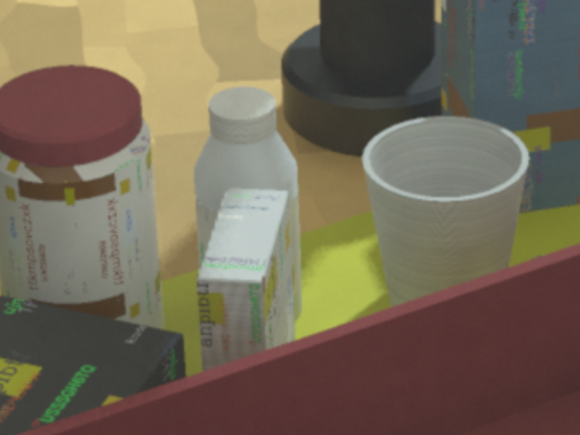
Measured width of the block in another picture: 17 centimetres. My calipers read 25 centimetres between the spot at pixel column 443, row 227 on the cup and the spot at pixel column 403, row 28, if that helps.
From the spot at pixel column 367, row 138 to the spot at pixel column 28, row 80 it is 31 centimetres.
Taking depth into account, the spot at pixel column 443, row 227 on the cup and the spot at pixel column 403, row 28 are 25 centimetres apart.
